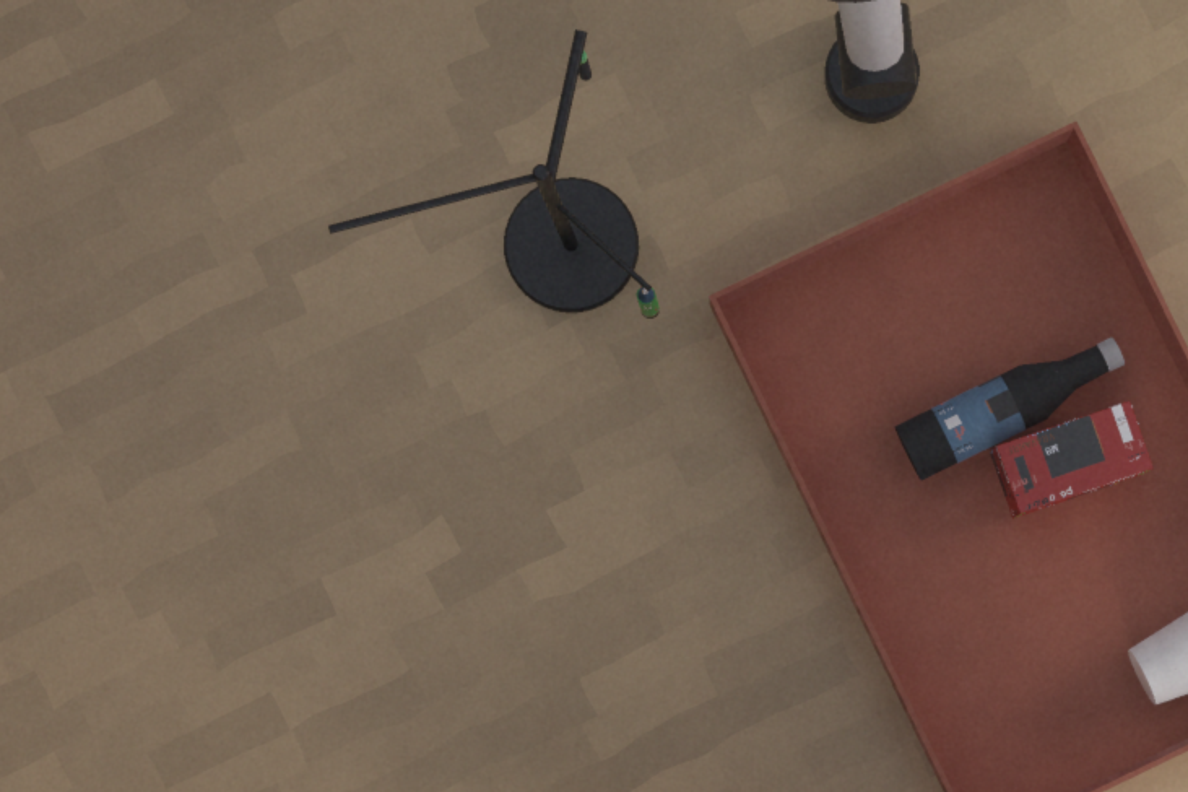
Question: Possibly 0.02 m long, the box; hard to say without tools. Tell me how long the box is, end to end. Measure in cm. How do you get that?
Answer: Depth ≈ 277.9 cm
Endpoints: (1002, 483), (1142, 435)
Size in pixels = sqrt((1142 - 1002)^2 + (483 - 435)^2) = 148 px
Focal length ≈ 2860 px
Real size = depth * size in pixels / focal length = 277.9 * 148 / 2860 = 14.4 cm
